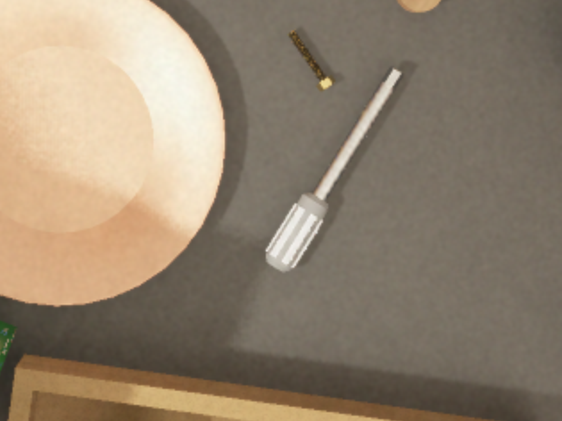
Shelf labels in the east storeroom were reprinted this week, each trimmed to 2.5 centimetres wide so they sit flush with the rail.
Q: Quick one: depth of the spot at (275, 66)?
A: 172 centimetres
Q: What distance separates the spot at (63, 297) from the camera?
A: 171 centimetres
